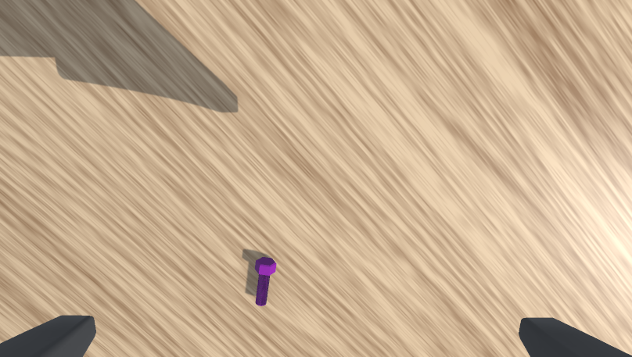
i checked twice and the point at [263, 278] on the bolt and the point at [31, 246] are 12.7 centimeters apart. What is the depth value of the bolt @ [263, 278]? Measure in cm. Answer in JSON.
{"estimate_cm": 22.5}

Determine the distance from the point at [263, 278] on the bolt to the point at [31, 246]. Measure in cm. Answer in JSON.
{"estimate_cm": 12.7}

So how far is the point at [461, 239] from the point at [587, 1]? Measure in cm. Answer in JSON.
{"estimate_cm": 12.5}

